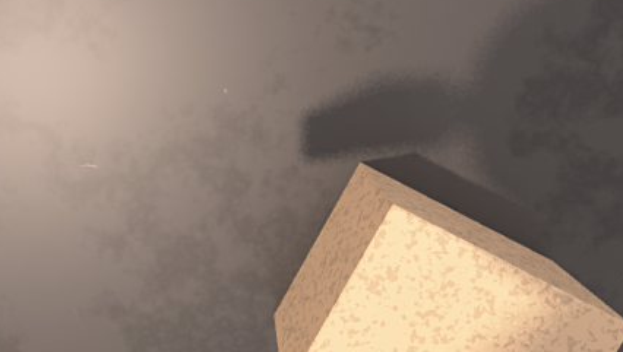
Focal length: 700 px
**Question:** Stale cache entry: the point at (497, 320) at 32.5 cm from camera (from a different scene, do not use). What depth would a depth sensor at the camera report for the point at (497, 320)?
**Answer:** 24 cm

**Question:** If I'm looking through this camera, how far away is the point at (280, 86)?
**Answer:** 27.3 cm

